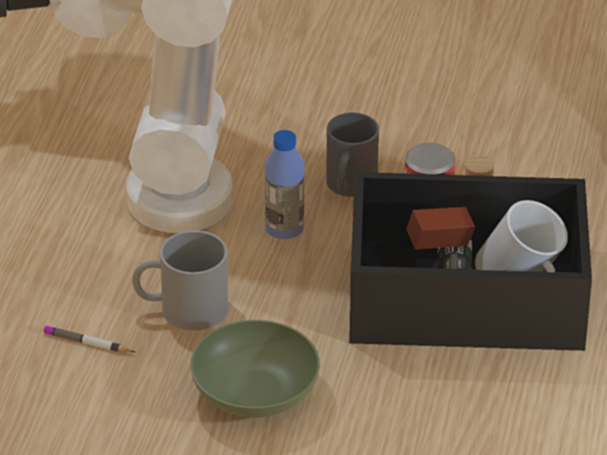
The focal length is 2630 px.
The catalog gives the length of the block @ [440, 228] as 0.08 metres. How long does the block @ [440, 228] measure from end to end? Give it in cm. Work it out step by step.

True size = 8.0 cm (your figure)
Answer: 8.0 cm
